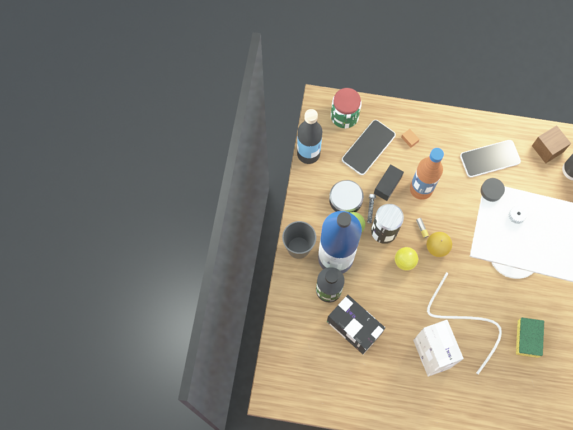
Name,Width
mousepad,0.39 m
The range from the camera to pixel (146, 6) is 3.28 m.
